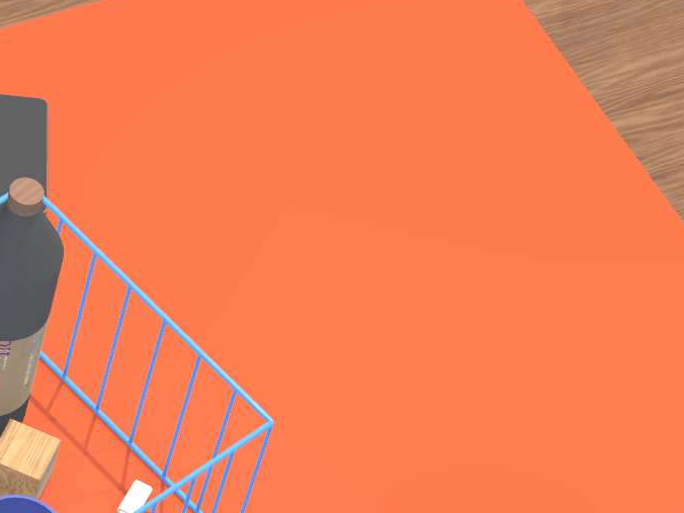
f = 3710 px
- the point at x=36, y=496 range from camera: 3.3 m.
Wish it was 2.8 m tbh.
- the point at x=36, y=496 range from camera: 3.3 m.
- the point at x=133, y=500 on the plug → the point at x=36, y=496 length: 0.1 m.
